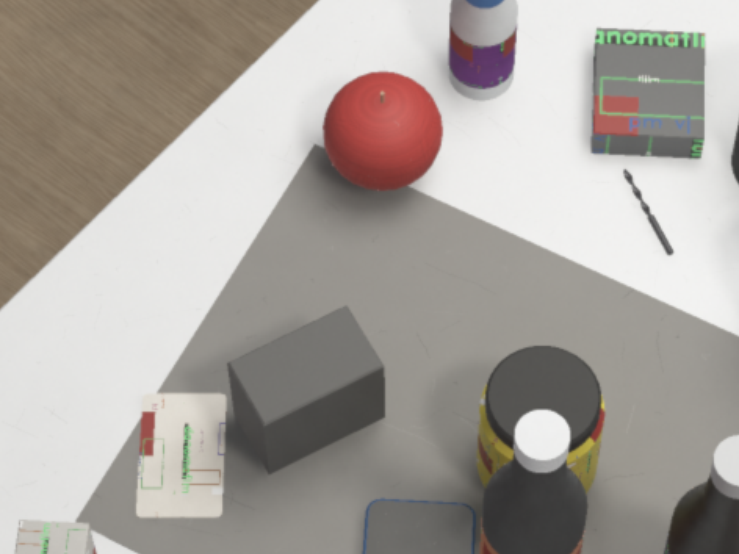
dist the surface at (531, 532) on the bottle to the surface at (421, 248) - 32 centimeters.
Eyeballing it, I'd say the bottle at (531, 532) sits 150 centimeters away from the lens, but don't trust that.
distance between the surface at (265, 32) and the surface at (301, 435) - 137 centimeters.
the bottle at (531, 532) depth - 149 centimeters.
